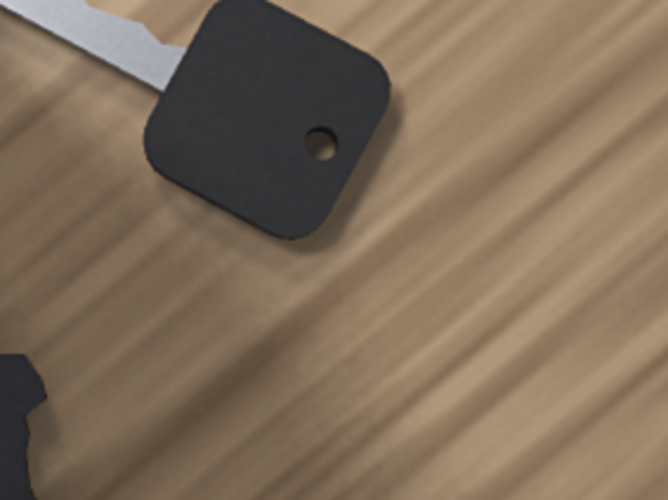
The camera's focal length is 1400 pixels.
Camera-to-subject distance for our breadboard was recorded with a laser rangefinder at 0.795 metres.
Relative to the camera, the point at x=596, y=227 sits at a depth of 0.172 metres.
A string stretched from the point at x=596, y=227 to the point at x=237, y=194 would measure 0.043 metres.
